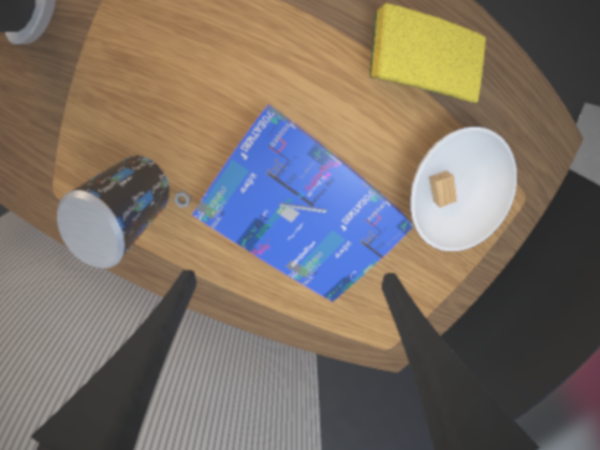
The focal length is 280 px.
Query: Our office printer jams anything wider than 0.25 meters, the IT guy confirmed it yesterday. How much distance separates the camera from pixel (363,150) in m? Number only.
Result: 0.269
